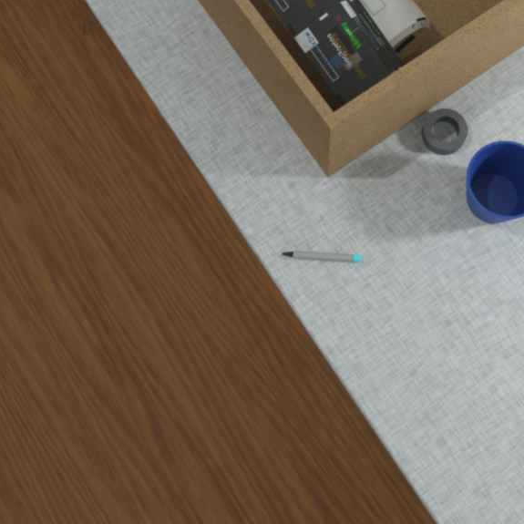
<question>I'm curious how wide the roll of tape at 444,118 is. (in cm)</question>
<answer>5cm</answer>
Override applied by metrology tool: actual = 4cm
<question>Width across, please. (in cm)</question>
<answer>4cm</answer>
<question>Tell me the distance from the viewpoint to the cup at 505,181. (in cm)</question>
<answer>76cm</answer>
